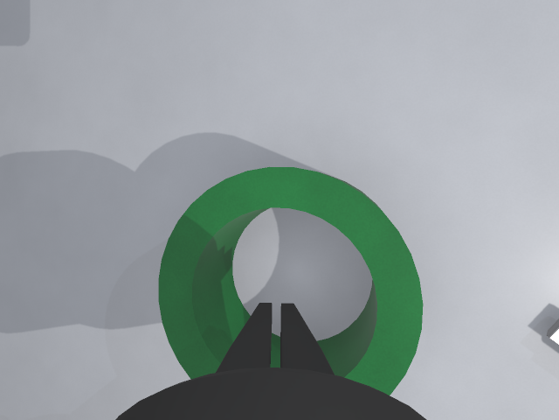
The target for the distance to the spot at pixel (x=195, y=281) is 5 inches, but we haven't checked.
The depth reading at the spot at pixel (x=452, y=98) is 6 inches.
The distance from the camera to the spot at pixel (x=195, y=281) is 6 inches.
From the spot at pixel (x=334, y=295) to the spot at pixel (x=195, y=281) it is 3 inches.
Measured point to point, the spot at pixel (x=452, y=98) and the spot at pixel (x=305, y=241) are 4 inches apart.
